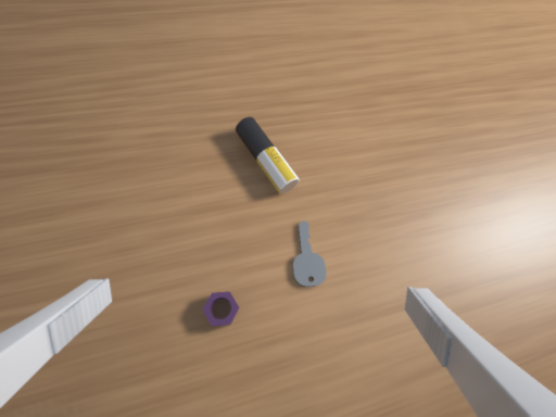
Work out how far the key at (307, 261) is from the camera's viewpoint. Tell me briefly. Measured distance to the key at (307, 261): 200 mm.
The camera is 200 mm from the key at (307, 261).
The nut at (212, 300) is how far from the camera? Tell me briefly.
The camera is 176 mm from the nut at (212, 300).
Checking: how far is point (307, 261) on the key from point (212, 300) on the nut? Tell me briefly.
It comes to 68 mm.
